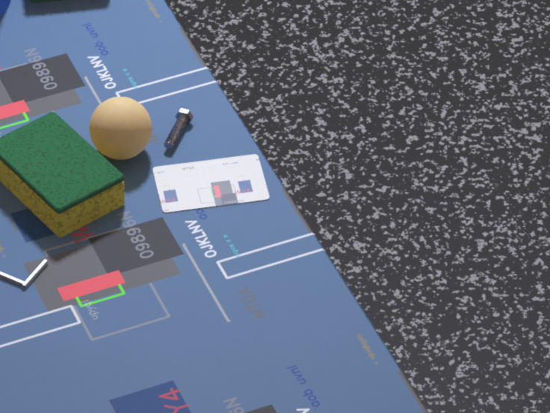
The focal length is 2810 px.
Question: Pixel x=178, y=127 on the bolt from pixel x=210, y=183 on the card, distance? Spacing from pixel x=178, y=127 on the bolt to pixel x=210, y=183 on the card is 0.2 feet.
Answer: I get 0.2 feet.

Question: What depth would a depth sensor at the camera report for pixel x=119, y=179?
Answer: The depth is 6.8 feet.

